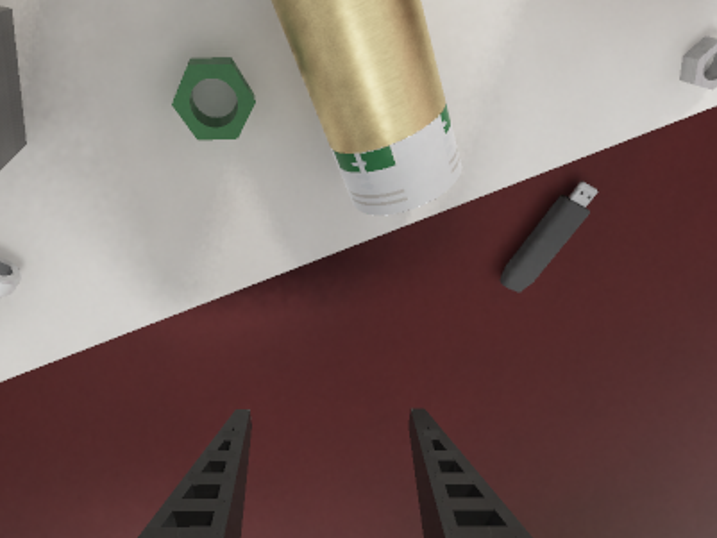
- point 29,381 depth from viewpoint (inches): 7.2
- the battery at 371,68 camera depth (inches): 4.7
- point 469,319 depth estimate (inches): 8.4
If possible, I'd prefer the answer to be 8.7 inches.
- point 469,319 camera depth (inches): 8.4
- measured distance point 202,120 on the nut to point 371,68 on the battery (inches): 2
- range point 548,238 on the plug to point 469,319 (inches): 1.7
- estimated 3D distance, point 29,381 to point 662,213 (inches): 9.8
